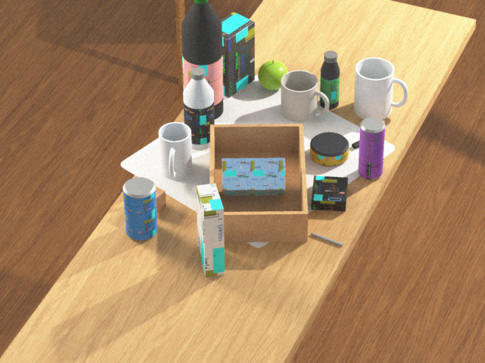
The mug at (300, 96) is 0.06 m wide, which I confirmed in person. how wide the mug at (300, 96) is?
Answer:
According to the information above, 0.06 m.
